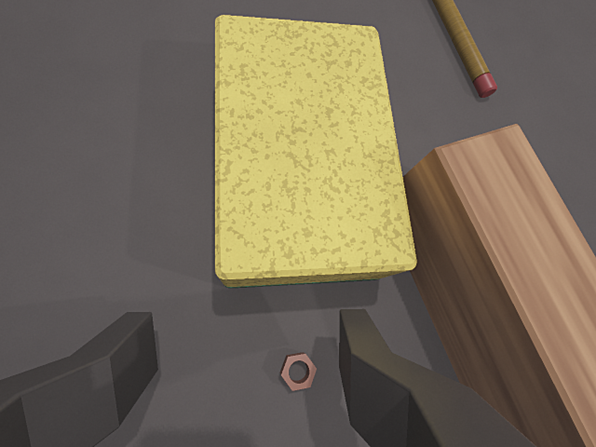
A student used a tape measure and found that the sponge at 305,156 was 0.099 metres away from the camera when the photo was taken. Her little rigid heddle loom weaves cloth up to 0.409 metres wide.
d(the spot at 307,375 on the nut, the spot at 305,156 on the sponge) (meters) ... 0.071
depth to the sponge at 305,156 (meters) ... 0.099
